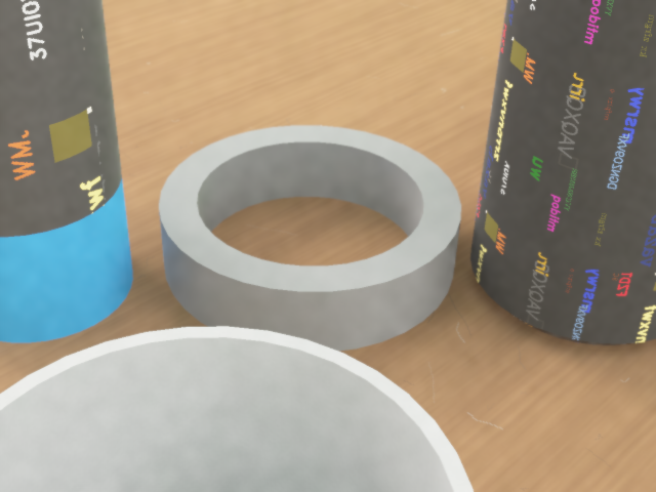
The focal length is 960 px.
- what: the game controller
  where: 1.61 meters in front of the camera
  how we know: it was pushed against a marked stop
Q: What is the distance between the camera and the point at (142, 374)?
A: 0.174 meters.
